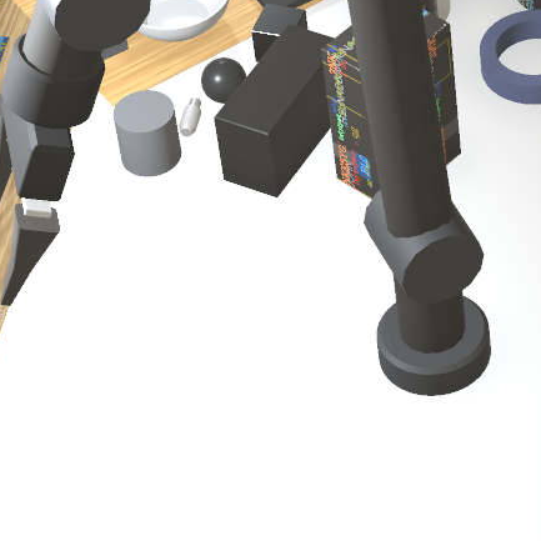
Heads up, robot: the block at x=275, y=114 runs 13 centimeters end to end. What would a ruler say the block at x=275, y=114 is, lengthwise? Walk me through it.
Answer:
True size ≈ 13.0 cm, as given
Answer: 13.0 cm
